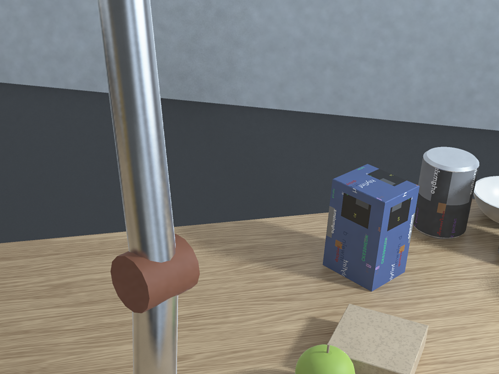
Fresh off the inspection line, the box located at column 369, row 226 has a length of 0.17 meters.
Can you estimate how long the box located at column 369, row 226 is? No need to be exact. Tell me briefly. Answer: 0.17 meters end to end.
